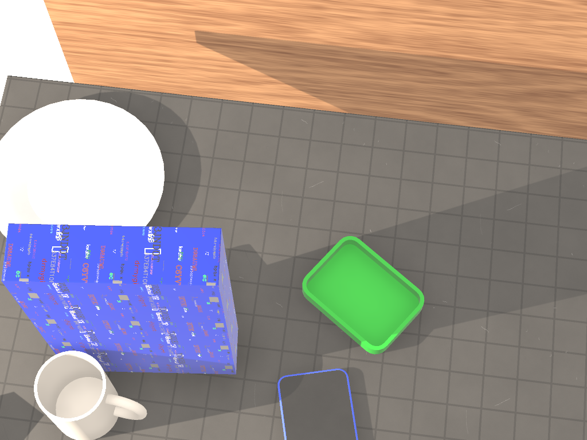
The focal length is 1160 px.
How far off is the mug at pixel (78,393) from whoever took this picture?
1.214 meters.
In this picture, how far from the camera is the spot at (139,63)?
1.634 meters.
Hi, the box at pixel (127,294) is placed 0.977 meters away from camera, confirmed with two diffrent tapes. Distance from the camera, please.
0.977 meters.
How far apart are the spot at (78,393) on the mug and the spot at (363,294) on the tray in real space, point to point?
0.319 meters.
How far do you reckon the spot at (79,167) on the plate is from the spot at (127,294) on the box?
0.368 meters.
